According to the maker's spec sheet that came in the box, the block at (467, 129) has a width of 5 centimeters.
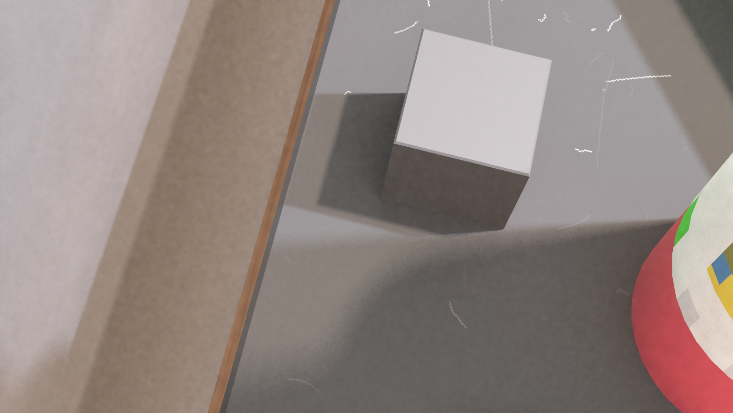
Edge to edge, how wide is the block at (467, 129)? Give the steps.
Physical size ~ 5.0 cm (your figure)
So the width is 5.0 cm.
